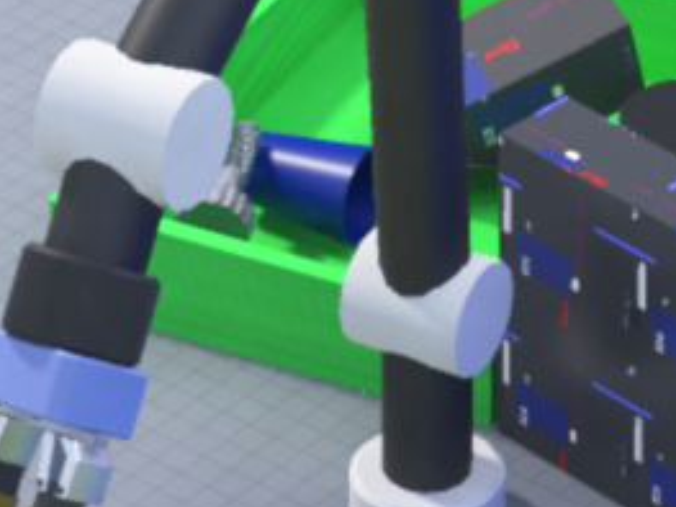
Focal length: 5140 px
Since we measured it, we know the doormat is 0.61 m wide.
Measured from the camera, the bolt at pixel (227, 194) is 3.13 m away.
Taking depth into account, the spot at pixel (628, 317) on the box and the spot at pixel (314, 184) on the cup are 0.33 m apart.
